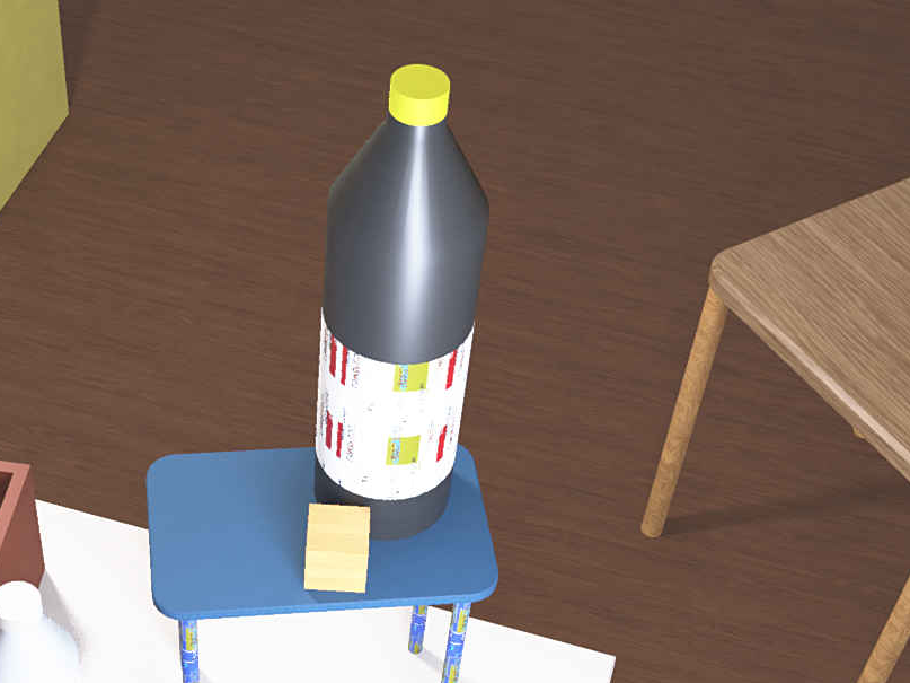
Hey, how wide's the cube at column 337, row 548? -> 3.6 centimetres
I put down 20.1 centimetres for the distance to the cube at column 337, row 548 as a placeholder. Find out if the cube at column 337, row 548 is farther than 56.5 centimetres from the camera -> Yes
